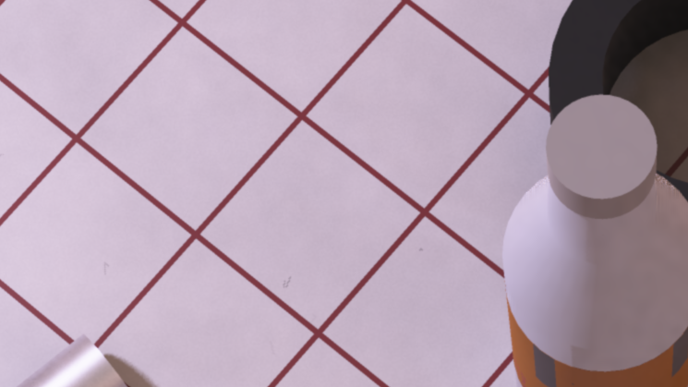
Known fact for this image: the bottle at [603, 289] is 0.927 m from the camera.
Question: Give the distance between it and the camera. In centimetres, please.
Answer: 92.7

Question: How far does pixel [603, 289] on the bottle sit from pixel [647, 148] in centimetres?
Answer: 6.9

